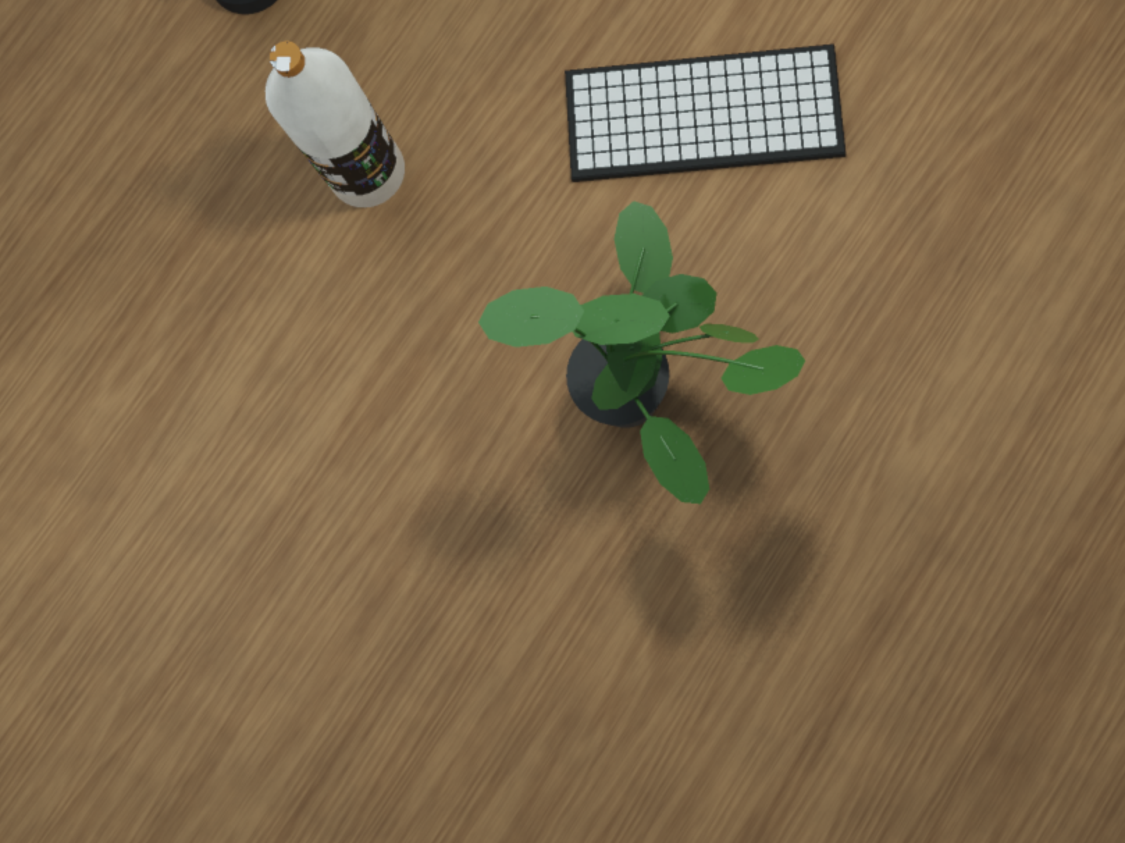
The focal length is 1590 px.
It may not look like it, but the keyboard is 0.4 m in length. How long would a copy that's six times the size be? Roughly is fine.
2.4 m.
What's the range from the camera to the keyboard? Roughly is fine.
2.4 m.
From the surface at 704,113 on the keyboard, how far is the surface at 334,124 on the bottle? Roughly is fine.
0.6 m.
